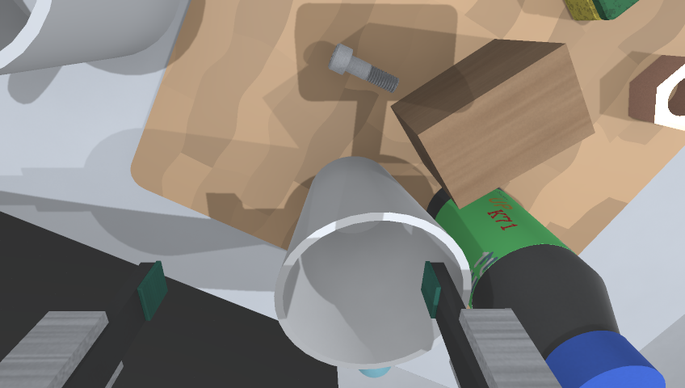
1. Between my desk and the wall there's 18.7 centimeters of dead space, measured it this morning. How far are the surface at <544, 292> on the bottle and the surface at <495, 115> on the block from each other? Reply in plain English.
Around 6.6 centimeters, point to point.
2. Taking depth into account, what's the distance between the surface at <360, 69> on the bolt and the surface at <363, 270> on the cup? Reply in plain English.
Close to 10 centimeters.
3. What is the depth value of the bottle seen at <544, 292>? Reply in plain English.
12.5 centimeters, roughly.
